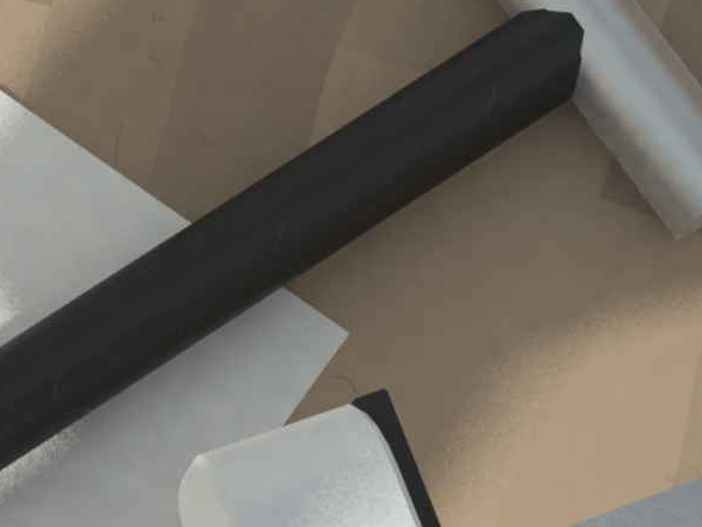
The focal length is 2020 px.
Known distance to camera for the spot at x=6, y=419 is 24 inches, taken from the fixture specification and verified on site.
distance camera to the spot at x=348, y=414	16.1 inches
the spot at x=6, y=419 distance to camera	24 inches
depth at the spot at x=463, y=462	25.5 inches
